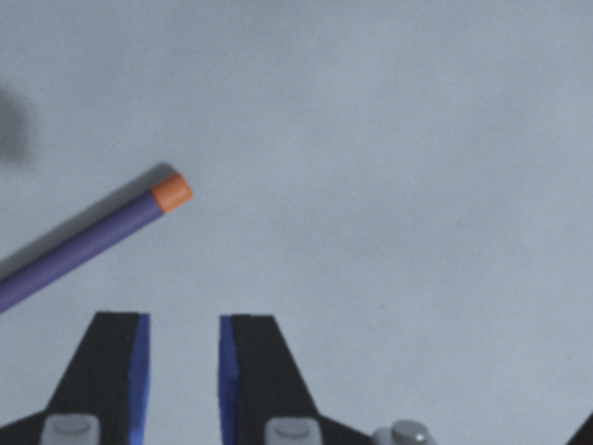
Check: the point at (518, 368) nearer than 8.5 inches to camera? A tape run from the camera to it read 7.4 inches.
Yes
